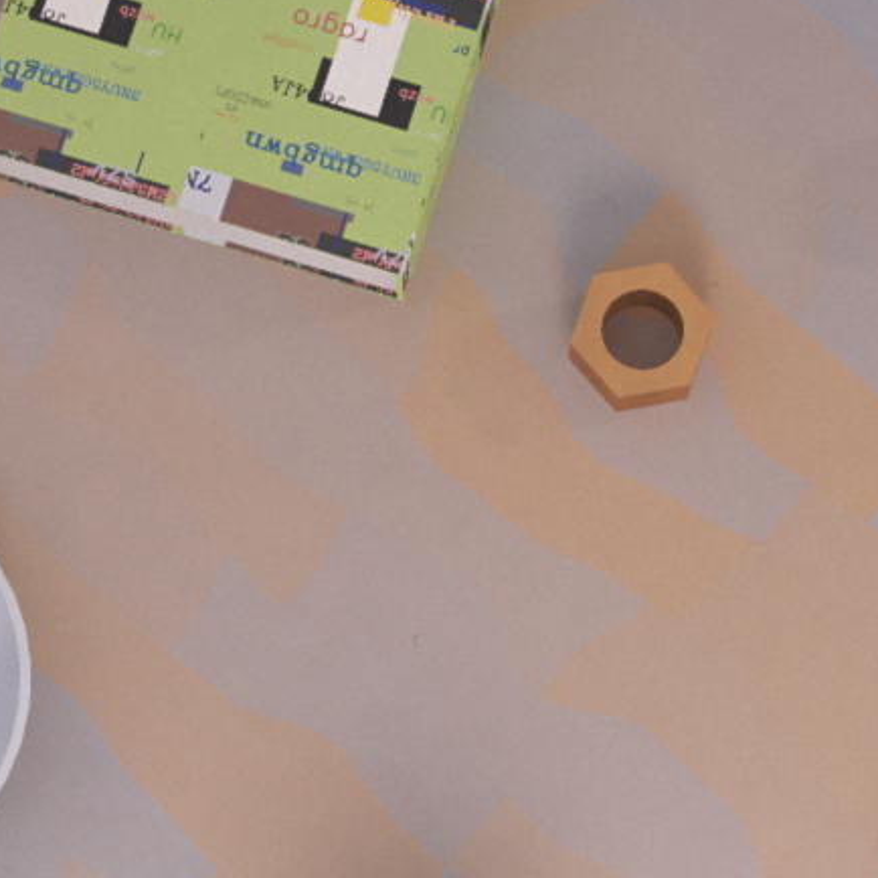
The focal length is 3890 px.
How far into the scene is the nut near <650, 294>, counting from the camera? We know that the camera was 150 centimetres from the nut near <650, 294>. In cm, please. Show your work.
Distance from the camera ≈ 150.0 cm, as given
There's nothing to calculate: the depth is 150.0 cm.
